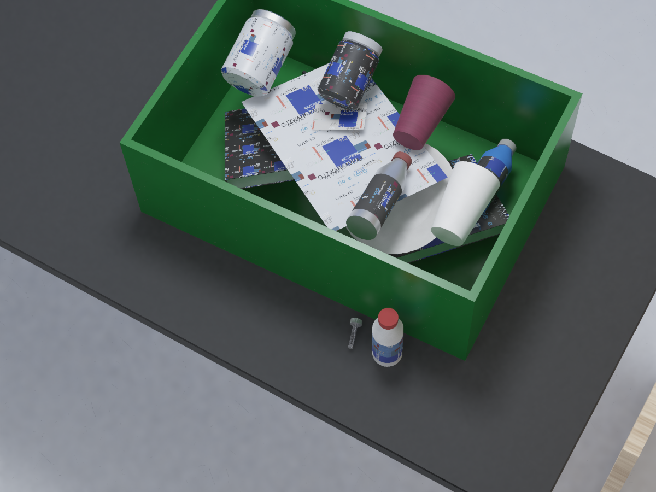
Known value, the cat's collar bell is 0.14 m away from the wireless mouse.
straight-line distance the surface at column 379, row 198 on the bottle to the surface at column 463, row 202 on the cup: 0.13 m.
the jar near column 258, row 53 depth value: 2.14 m.
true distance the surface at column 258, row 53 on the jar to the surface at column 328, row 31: 0.18 m.
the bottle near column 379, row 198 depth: 2.02 m.
